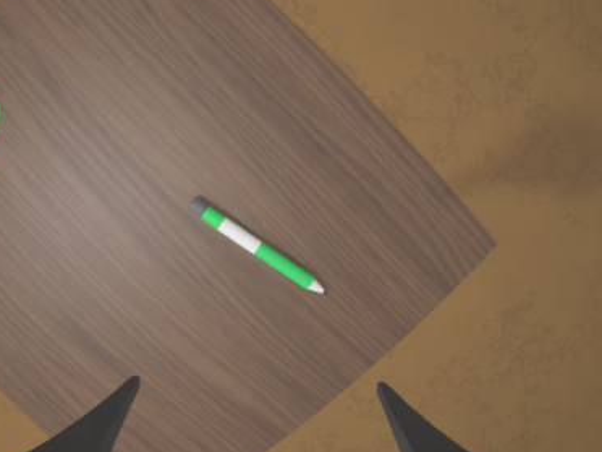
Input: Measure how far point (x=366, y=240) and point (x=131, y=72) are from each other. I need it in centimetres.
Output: Looks like 21.7 cm.
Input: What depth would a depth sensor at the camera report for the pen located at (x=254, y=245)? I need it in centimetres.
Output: Around 34.6 cm.
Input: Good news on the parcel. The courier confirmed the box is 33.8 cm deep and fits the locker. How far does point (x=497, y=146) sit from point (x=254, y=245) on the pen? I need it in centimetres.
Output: About 20.5 cm.
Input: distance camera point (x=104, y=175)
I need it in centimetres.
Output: Looks like 33.9 cm.
